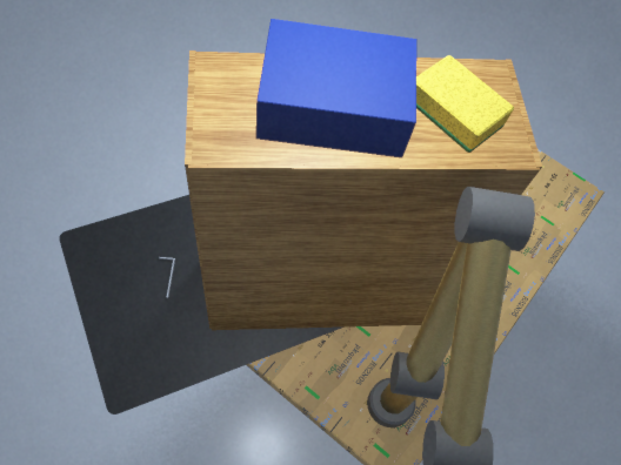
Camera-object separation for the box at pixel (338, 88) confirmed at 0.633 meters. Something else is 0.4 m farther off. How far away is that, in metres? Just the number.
1.033
